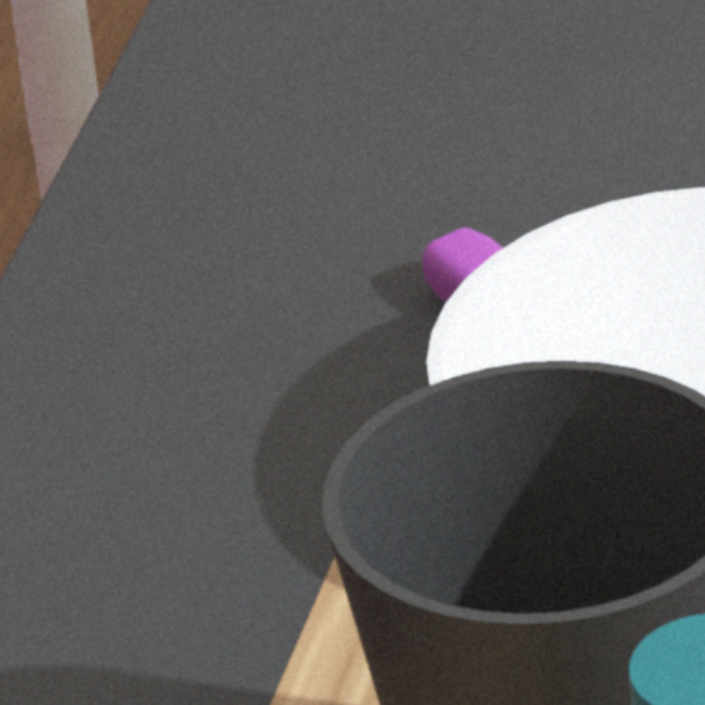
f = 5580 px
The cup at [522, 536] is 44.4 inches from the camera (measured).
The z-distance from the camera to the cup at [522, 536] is 44.4 inches.
